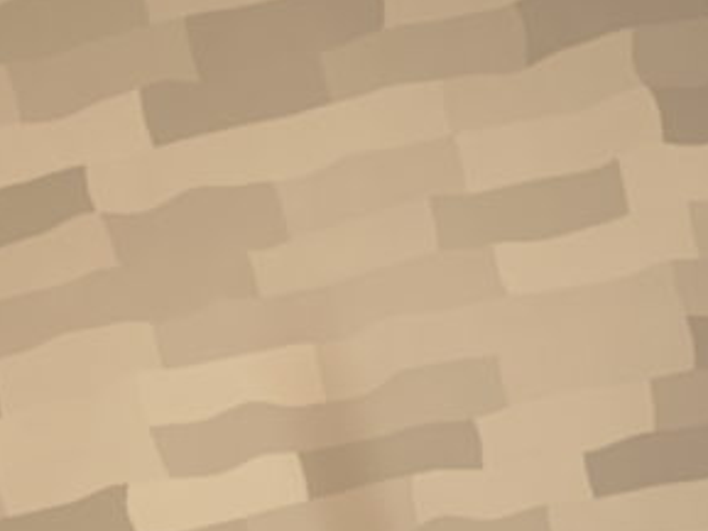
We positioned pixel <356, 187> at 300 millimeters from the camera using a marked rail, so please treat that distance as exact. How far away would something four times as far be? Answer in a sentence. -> That comes to 1200 millimeters.
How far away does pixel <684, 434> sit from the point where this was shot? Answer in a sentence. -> Pixel <684, 434> has a depth from the camera of 283 millimeters.
